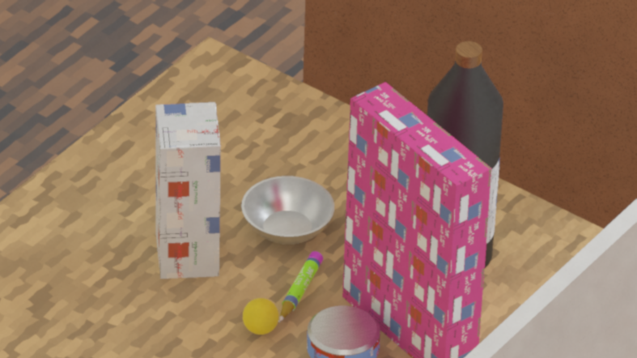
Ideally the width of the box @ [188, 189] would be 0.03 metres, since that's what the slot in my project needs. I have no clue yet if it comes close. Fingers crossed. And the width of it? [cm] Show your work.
Depth ~ 471.8 cm
Endpoints: (156, 190), (219, 190)
Span in the image = 219 - 156 = 63 px
Focal length ~ 4030 px
Real span = depth * span in the image / focal length = 471.8 * 63 / 4030 = 7.4 cm
